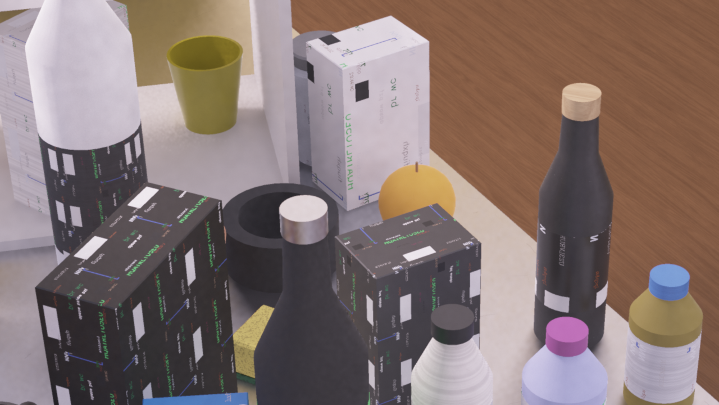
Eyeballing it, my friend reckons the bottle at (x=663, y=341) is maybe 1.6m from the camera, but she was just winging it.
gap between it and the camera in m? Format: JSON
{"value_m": 1.27}

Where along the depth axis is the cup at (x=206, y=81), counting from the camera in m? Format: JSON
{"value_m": 1.63}

